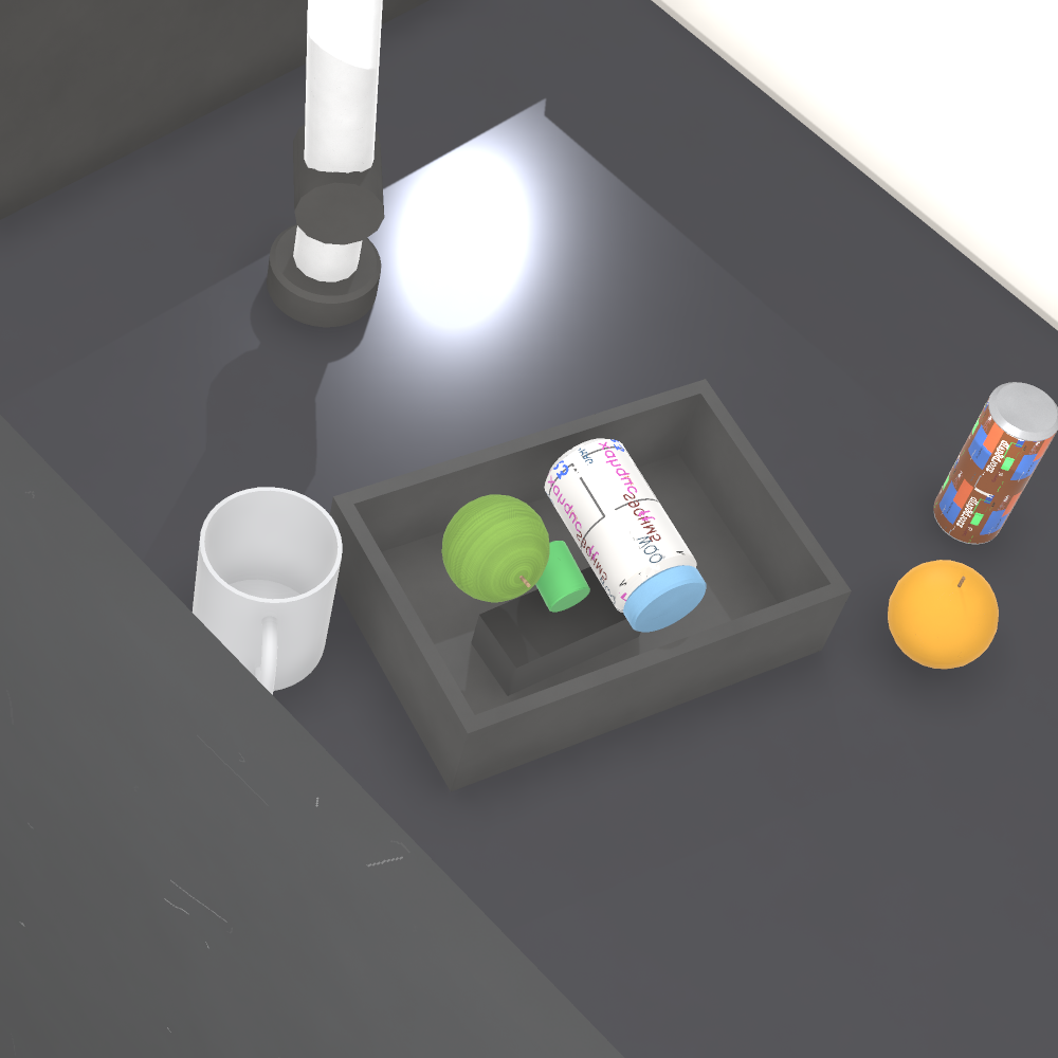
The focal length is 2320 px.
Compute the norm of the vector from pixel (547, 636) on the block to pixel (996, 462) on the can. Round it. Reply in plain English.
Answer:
Somewhere around 35 centimeters.
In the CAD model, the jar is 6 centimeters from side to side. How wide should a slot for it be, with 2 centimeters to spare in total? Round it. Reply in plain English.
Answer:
That would be 8 centimeters.
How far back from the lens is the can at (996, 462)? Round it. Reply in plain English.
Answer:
It's 161 centimeters away.
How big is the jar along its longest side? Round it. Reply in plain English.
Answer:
13 centimeters.
